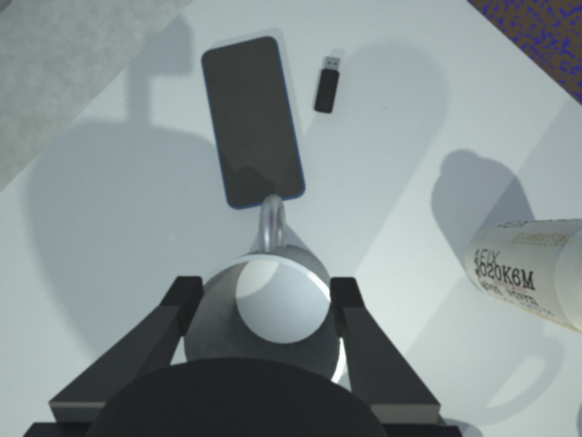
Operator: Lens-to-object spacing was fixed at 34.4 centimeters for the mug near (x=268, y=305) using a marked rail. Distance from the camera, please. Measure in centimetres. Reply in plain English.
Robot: That's given as 34.4 centimeters.
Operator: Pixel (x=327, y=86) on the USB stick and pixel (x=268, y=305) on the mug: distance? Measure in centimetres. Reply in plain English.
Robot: I get 25.8 centimeters.
